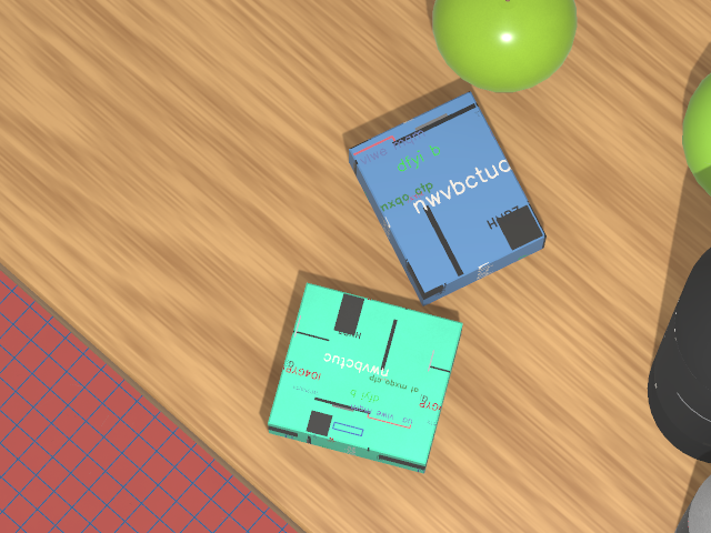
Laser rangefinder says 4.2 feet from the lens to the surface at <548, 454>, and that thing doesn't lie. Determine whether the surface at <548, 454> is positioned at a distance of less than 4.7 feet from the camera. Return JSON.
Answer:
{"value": true}
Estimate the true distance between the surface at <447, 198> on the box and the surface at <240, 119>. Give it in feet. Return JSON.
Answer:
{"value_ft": 0.3}
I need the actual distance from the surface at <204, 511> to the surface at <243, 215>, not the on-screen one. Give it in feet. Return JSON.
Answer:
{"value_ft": 2.2}
